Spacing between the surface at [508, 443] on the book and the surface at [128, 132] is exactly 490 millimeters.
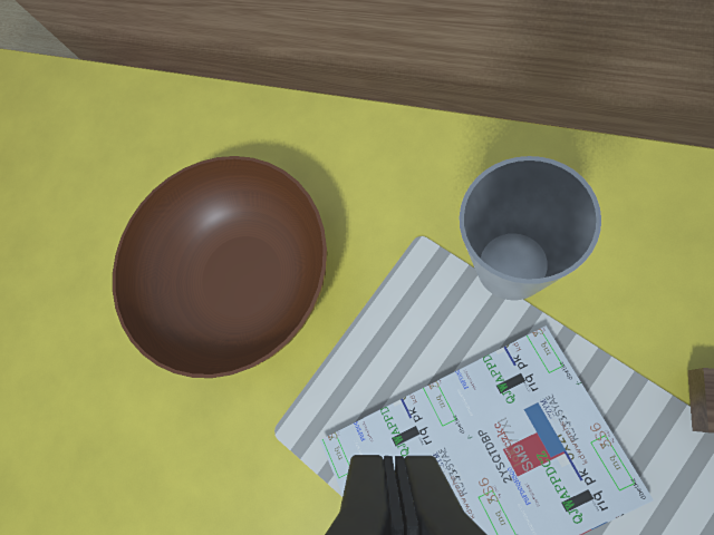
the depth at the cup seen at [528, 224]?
about 415 millimeters
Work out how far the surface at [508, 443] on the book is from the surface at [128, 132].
490 millimeters
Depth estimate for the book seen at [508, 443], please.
about 388 millimeters
